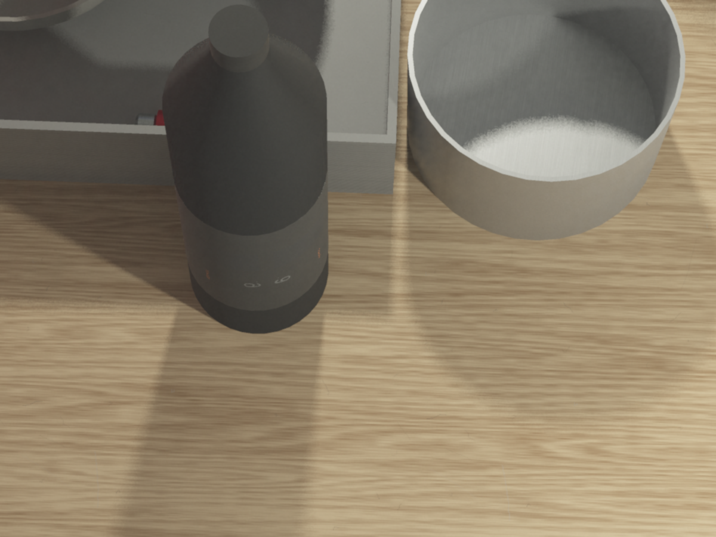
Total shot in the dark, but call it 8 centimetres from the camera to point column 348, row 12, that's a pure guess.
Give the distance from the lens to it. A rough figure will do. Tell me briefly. Roughly 142 centimetres.
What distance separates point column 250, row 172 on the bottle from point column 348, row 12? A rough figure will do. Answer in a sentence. The distance is about 33 centimetres.
